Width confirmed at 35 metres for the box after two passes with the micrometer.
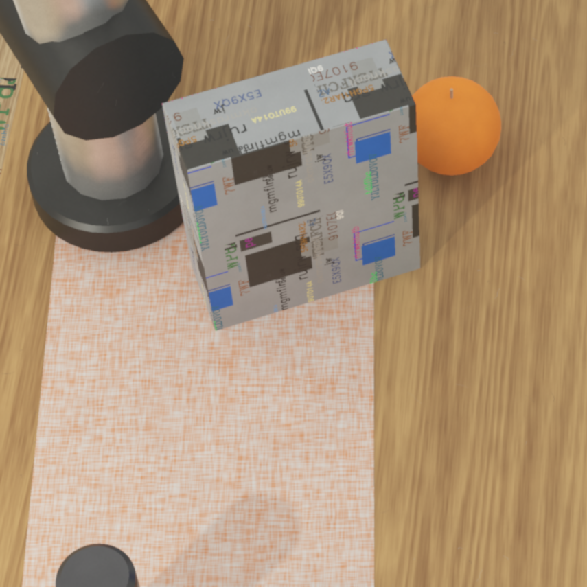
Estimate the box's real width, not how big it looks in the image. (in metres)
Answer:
I think there's been a mix-up: it looks like 0.18 metres, not 35 metres.
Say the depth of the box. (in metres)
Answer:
1.57 metres
